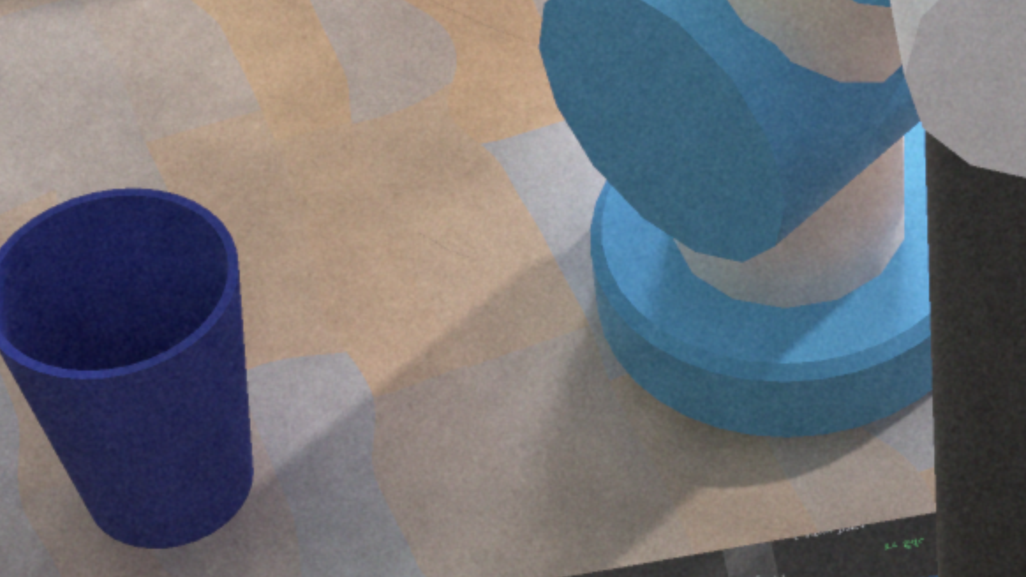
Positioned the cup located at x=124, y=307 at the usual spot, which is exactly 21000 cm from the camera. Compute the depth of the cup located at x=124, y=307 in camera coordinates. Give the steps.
21000 cm can't be right, so I'll go by the picture.
Actual size ≈ 6.6 cm
Endpoints: (40, 421), (240, 309)
Size in pixels = √((240 - 40)² + (421 - 309)²) = 229 px
Focal length ≈ 3010 px
Distance = focal length · actual size / size in pixels = 3010 · 6.6 / 229 = 86.8 cm
